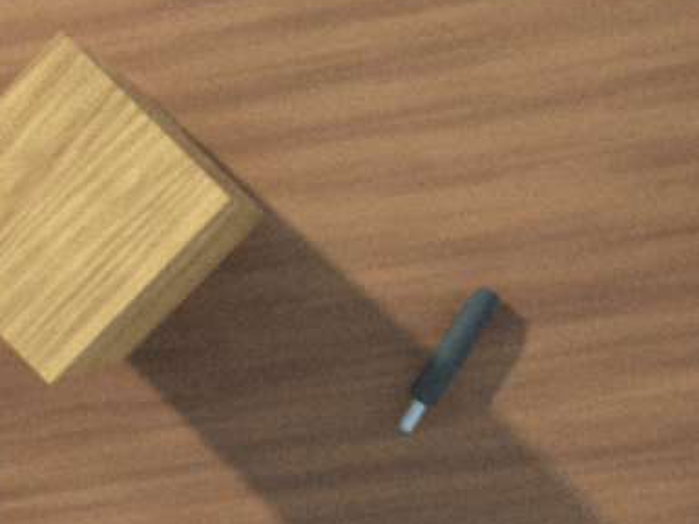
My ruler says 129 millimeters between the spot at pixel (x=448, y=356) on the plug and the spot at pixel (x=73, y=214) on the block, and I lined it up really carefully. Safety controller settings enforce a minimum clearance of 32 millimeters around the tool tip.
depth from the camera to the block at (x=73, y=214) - 254 millimeters
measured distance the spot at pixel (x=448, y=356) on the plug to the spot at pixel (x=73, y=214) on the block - 129 millimeters
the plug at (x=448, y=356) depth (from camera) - 317 millimeters
